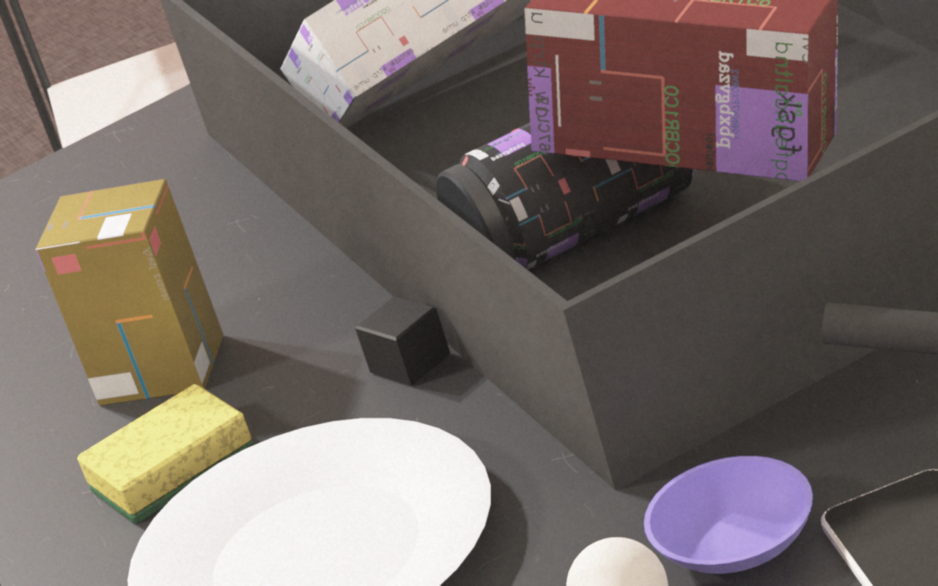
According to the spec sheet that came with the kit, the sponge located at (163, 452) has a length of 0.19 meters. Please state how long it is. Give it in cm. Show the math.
Real size = 19.0 cm (from the question)
So the length is 19.0 cm.
